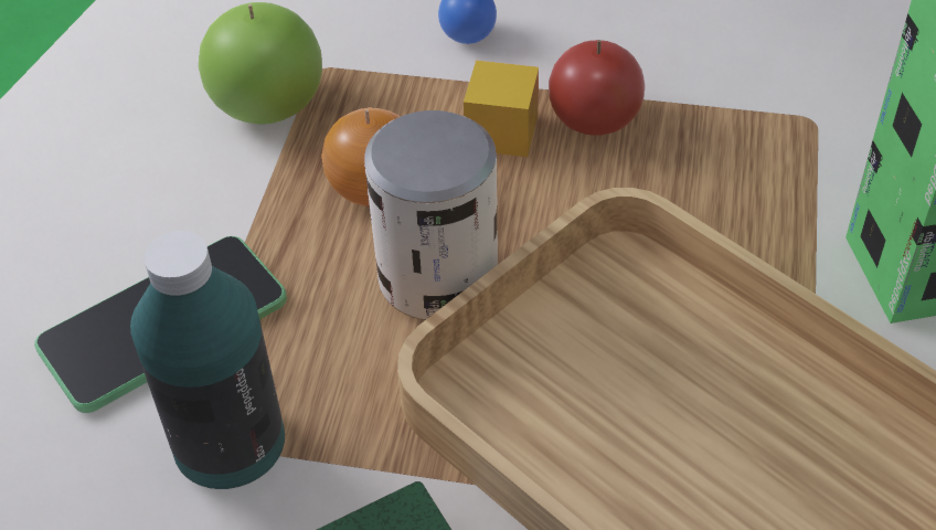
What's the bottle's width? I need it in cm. 6.1 centimetres
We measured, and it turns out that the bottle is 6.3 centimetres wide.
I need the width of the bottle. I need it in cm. 6.3 centimetres
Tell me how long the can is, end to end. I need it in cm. 11.7 centimetres
